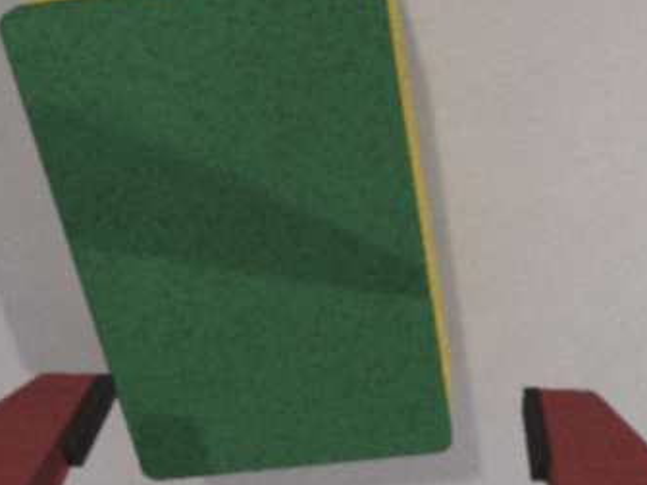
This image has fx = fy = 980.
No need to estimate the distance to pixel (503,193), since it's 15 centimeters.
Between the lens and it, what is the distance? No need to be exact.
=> 15 centimeters.
